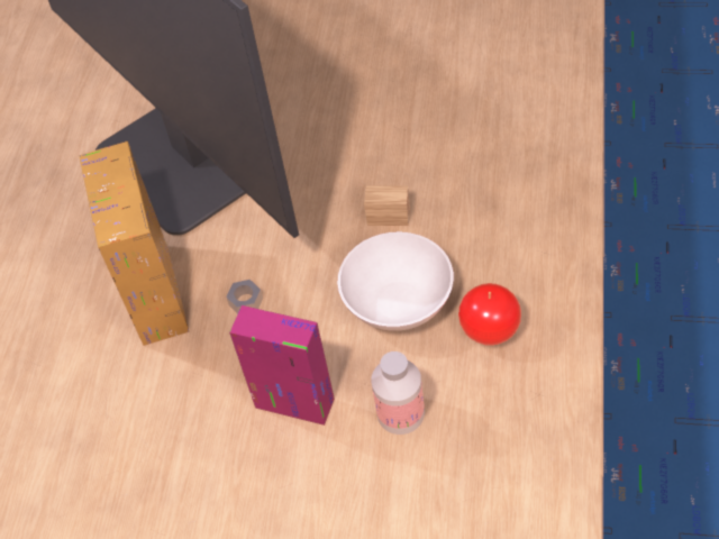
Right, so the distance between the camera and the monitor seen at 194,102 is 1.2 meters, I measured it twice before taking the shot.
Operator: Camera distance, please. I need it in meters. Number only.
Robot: 1.2
